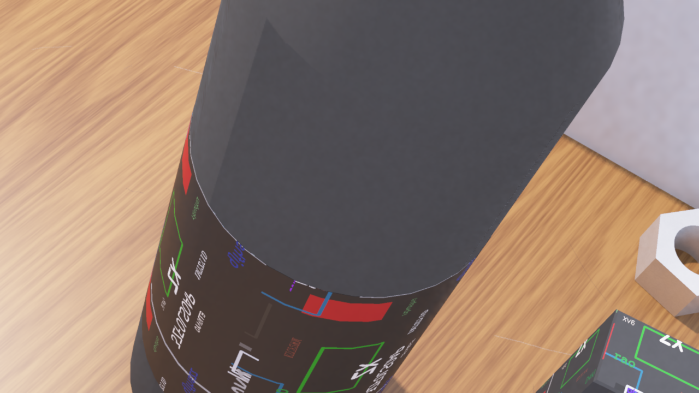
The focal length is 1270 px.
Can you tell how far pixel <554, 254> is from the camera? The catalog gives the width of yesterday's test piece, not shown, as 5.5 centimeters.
It's 53.4 centimeters away.
